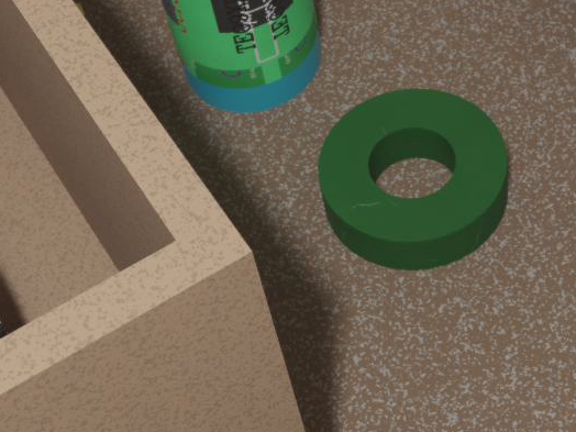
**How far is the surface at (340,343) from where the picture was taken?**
53 centimetres

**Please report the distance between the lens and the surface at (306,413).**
52 centimetres

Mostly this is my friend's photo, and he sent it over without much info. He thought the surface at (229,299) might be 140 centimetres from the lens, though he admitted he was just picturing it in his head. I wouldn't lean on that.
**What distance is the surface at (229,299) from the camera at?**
36 centimetres

